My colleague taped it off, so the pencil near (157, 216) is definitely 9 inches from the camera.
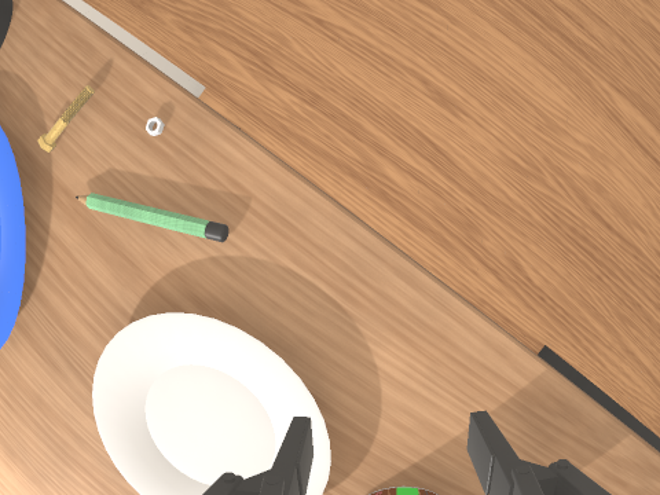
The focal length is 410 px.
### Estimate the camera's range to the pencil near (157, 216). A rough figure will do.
9 inches.

